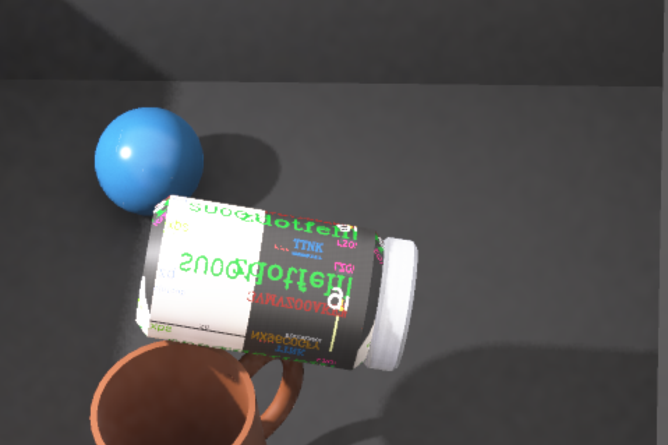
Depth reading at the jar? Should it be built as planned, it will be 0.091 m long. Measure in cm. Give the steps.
Real size ≈ 11.7 cm
Edge pixels: (146, 263), (410, 307)
Apparent size = √((410 − 146)² + (307 − 263)²) = 268 px
Focal length ≈ 2280 px
Distance from the camera = focal length × real size ÷ apparent size = 2280 × 11.7 ÷ 268 = 99.5 cm
